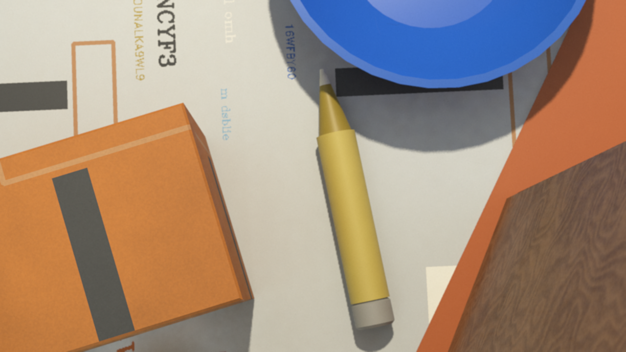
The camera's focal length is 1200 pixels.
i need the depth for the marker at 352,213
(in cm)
43.1 cm
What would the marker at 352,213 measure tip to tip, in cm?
9.6 cm
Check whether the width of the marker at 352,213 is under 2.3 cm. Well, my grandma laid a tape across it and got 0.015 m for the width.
yes
